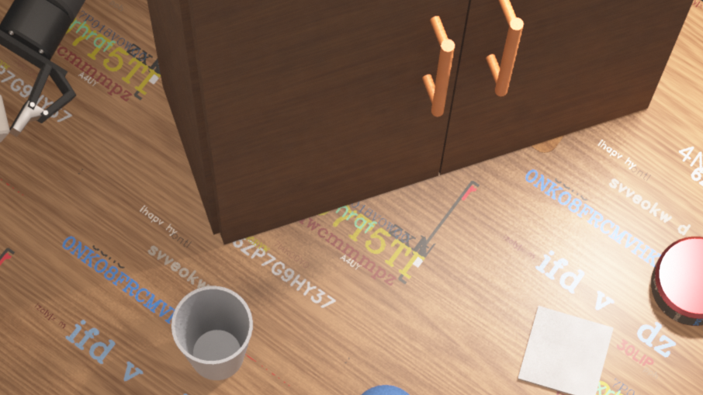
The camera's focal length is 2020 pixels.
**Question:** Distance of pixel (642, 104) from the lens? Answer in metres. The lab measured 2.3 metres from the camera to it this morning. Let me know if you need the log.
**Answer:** 2.3

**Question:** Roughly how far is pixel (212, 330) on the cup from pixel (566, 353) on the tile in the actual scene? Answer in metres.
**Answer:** 0.4

